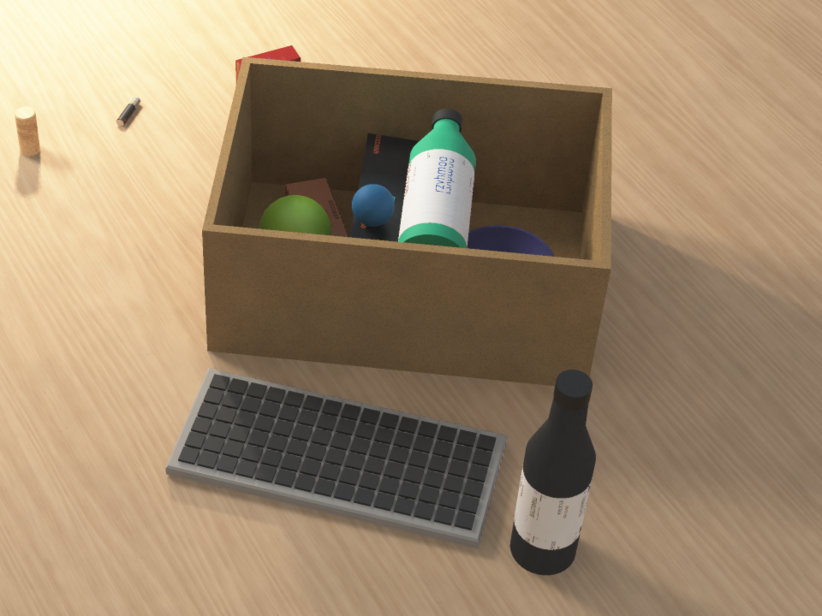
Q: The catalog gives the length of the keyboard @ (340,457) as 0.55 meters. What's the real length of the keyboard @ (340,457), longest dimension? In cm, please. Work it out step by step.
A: Physical size ≈ 55.0 cm (your figure)
No estimate is needed, so the answer is 55.0 cm.
